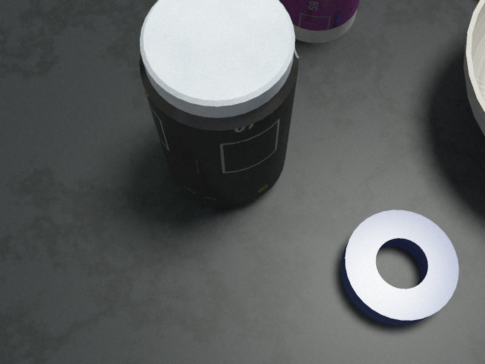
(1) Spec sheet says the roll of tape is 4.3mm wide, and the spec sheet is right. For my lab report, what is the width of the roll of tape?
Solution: Roughly 68mm. The 4.3mm figure must have the wrong number or unit.
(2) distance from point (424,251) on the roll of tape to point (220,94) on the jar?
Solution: roughly 174mm
